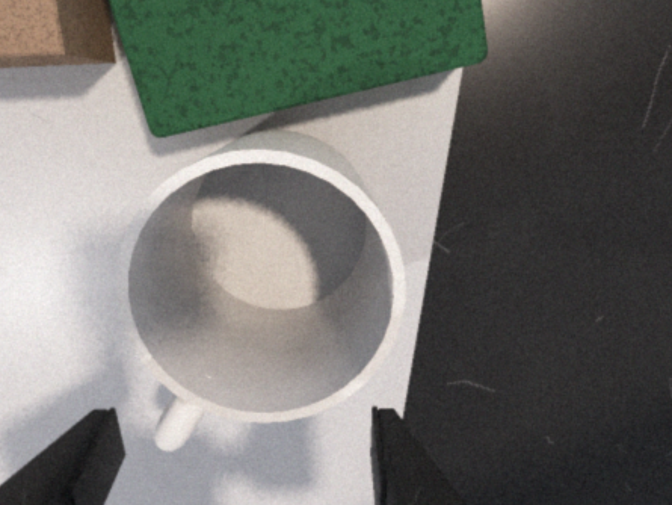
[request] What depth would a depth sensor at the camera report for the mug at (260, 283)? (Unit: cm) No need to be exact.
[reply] 22 cm
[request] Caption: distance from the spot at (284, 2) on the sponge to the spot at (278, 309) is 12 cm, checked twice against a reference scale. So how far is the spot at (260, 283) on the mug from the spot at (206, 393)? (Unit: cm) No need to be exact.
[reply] 8 cm
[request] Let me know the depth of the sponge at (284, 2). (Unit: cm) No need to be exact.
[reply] 18 cm
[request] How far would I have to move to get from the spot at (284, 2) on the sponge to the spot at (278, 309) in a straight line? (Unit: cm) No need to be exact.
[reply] 12 cm
